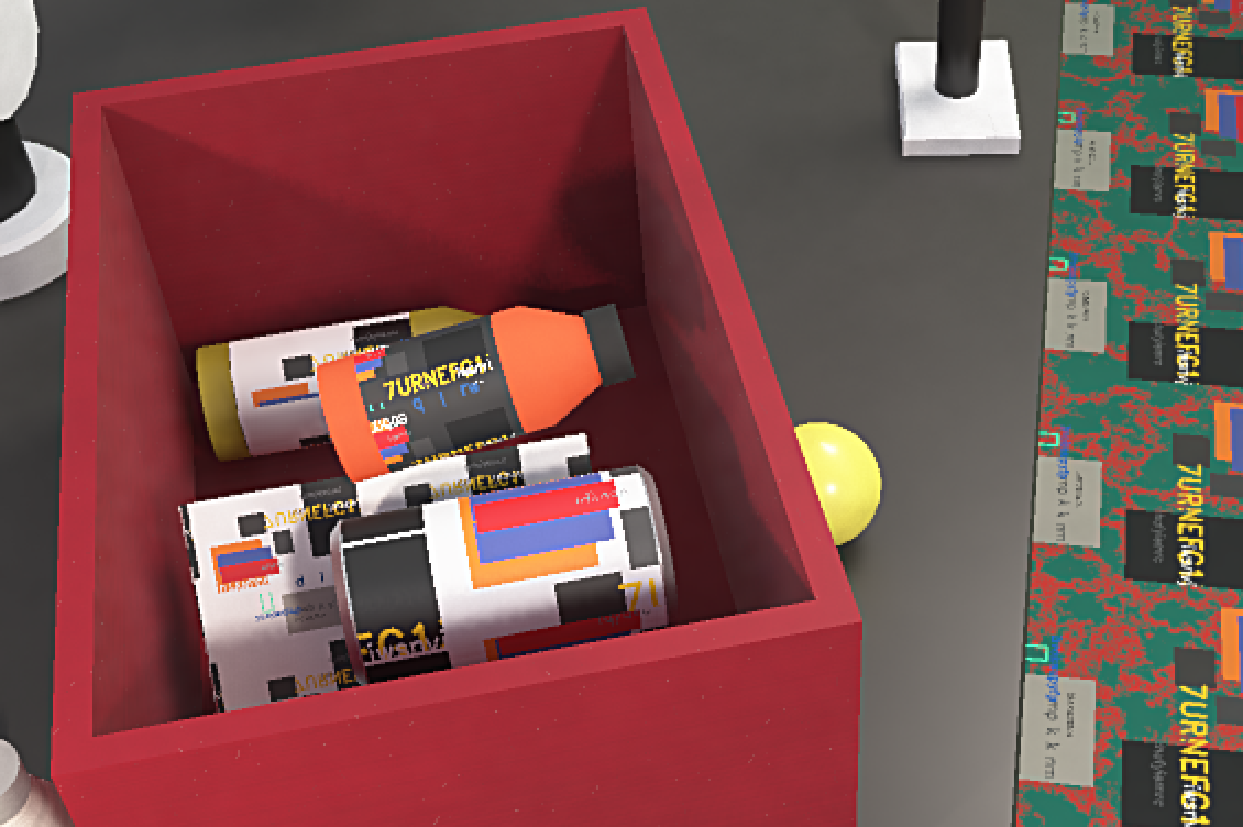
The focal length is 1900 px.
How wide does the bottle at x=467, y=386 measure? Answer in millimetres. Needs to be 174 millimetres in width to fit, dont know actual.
47 millimetres
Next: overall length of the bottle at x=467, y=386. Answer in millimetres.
116 millimetres
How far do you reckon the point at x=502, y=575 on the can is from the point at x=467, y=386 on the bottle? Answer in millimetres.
76 millimetres
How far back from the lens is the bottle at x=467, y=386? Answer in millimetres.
714 millimetres
